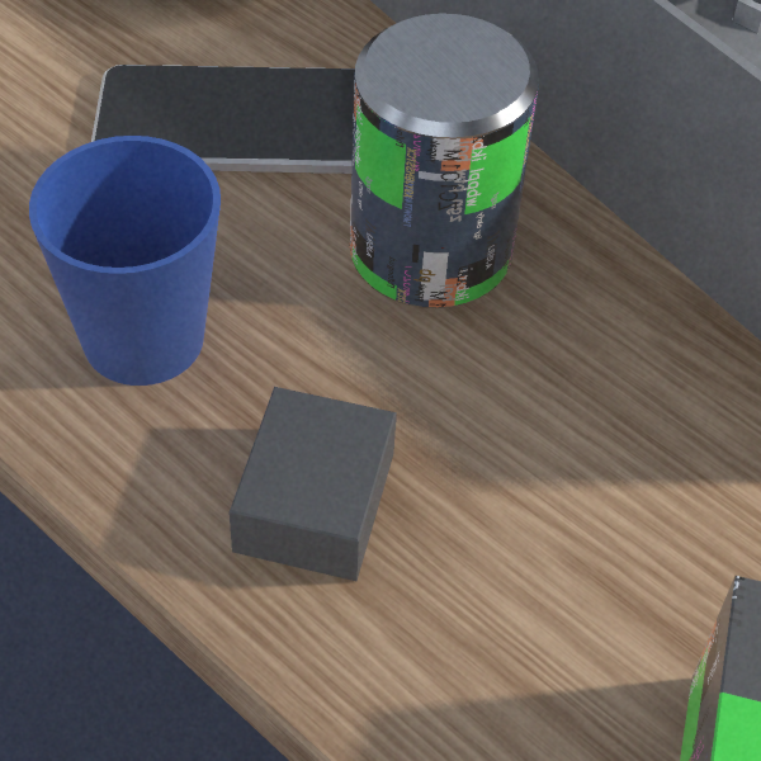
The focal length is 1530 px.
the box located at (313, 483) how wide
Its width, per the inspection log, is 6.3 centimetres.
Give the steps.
True span ≈ 6.3 cm (given)
There's nothing to calculate: the width is 6.3 cm.
